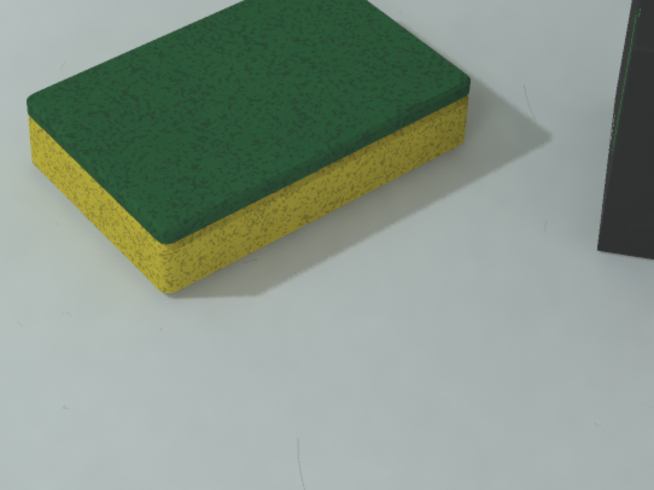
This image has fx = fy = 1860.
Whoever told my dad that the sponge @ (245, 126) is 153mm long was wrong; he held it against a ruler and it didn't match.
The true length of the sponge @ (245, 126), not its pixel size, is 113mm.
